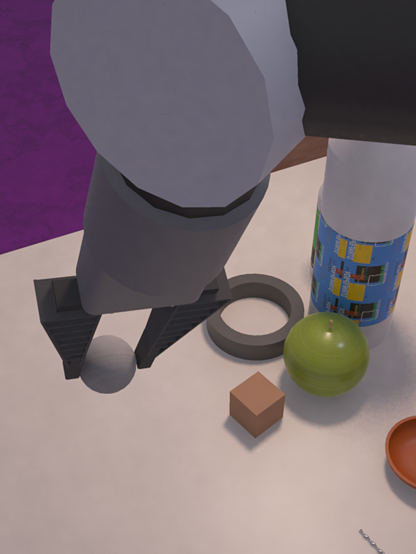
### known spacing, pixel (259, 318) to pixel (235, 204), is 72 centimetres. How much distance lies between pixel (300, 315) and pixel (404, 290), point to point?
17.7 centimetres

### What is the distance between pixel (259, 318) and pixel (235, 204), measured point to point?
72 centimetres

